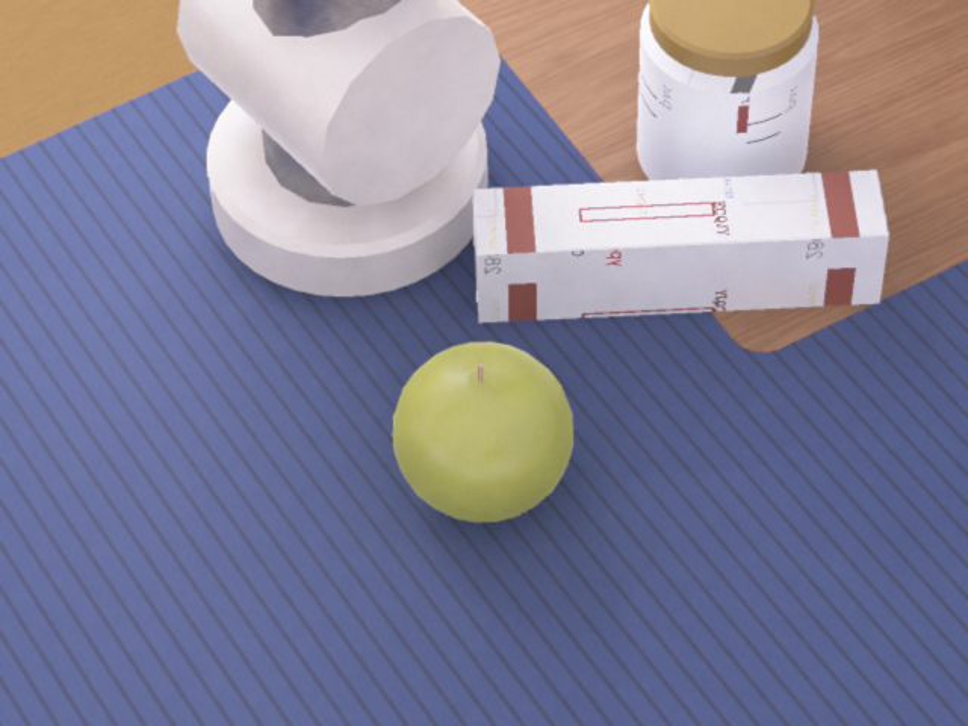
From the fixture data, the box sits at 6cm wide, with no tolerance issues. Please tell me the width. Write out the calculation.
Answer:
True size = 6.0 cm, as given
Answer: 6.0 cm
